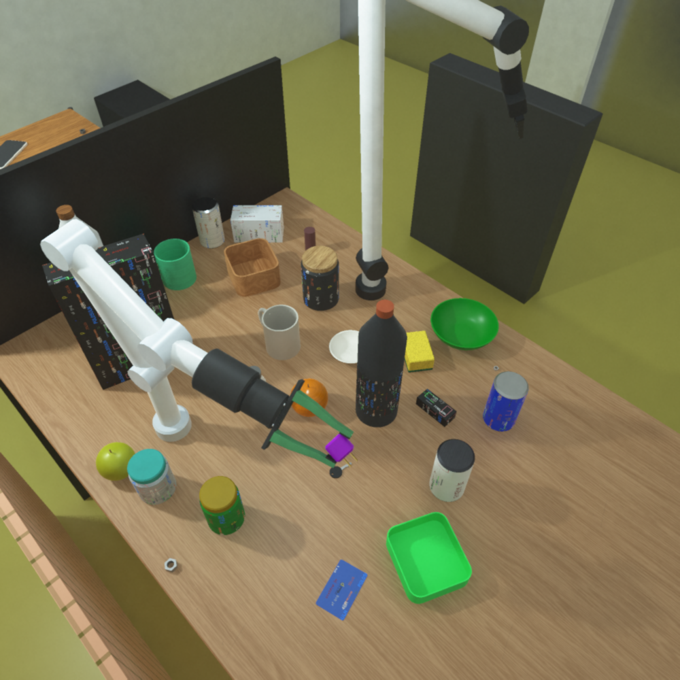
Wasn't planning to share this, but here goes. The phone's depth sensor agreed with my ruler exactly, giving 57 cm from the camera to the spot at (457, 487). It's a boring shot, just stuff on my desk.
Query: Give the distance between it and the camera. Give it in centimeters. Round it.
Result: 57 cm
